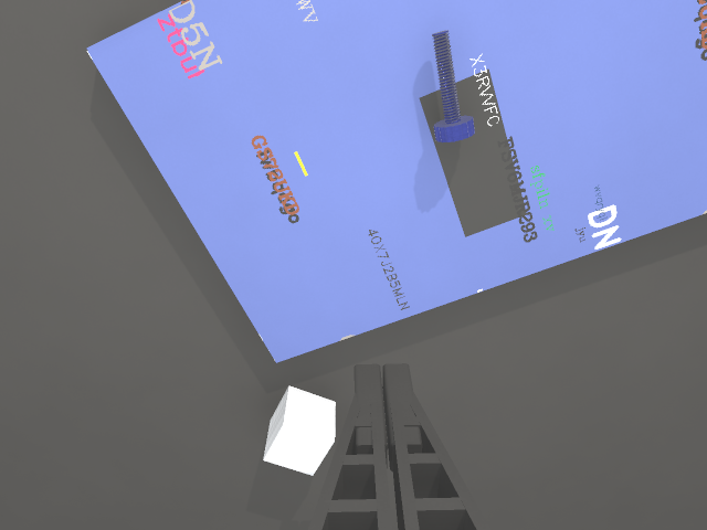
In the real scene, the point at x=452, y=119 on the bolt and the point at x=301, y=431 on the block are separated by 158 millimetres, point to point.
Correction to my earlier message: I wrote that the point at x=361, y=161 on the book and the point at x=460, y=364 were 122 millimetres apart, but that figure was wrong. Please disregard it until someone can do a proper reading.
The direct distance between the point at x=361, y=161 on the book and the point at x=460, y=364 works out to 123 millimetres.
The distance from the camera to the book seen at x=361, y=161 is 192 millimetres.
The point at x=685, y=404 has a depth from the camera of 270 millimetres.
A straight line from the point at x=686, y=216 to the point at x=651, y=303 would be 52 millimetres long.
